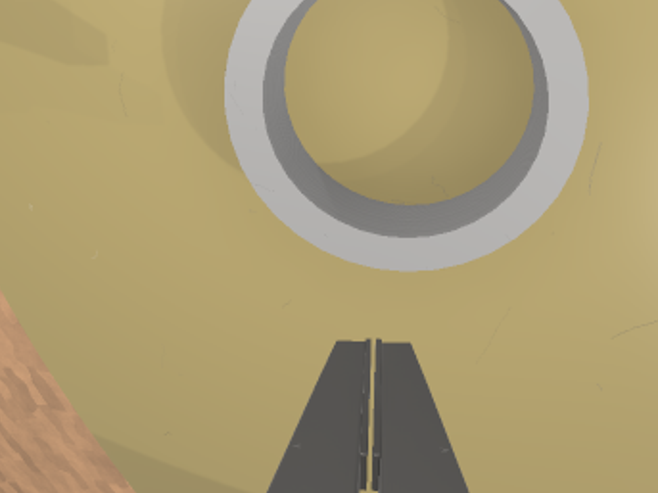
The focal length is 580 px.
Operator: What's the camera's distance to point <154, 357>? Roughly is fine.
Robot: Roughly 23 cm
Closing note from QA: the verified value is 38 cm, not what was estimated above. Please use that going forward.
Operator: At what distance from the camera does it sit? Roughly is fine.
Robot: 38 cm
